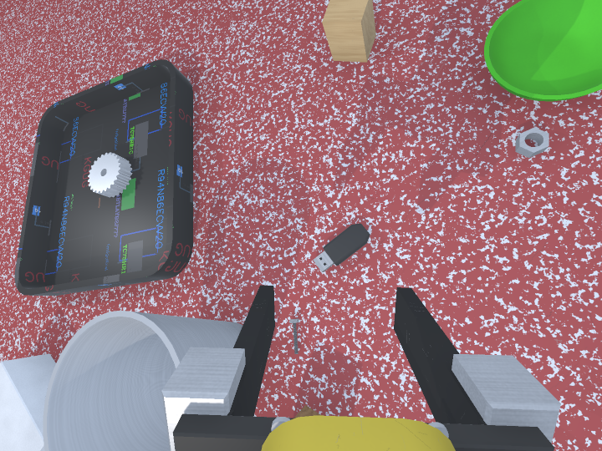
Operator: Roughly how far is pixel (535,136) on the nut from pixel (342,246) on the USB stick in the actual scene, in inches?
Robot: 6 inches
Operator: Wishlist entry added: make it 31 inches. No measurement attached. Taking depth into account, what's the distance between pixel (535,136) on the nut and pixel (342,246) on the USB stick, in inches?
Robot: 6 inches
